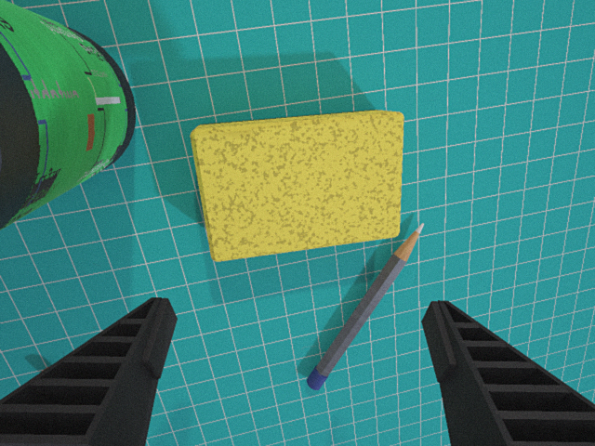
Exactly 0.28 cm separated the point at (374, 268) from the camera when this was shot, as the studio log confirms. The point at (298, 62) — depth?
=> Depth: 17.1 cm.
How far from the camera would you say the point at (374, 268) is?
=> 0.28 cm can't be right. It looks like about 21.8 cm.
